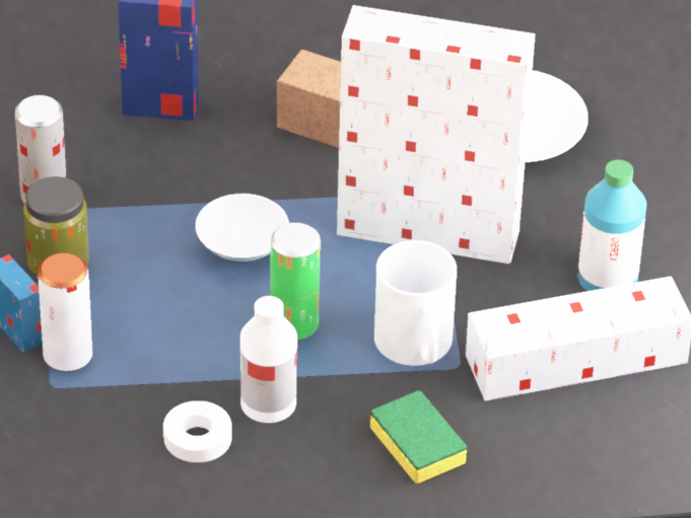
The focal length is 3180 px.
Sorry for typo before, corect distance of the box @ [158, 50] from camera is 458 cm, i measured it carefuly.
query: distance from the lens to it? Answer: 458 cm
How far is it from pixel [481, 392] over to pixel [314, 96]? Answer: 56 cm
